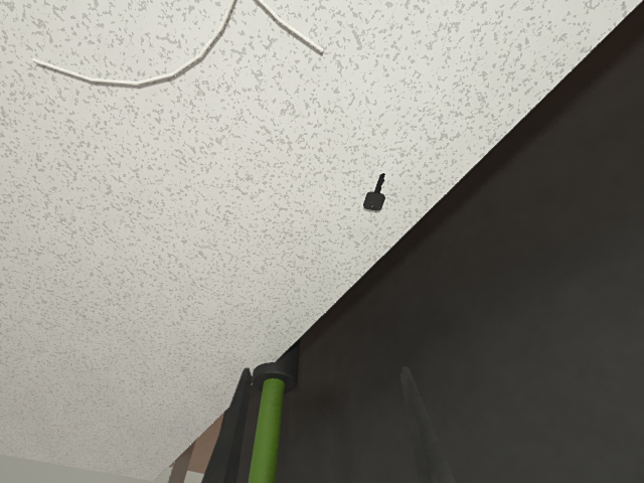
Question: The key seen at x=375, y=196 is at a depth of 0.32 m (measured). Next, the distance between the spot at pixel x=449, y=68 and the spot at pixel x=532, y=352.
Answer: 0.294 m

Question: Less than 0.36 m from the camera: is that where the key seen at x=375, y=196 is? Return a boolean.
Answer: true

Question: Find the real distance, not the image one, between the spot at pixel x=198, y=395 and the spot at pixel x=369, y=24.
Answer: 0.631 m

